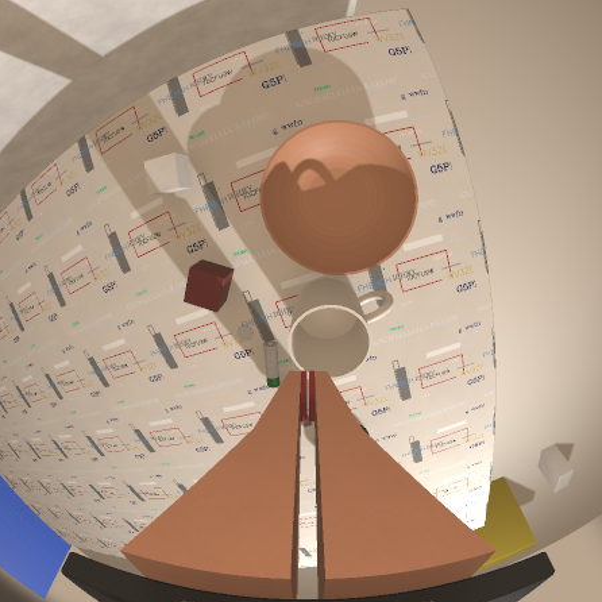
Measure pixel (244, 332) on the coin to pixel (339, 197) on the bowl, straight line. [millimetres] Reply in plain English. Approximately 212 mm.
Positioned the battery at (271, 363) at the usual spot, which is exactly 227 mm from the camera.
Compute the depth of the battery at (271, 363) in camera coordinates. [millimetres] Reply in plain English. Using the given value, 227 mm.
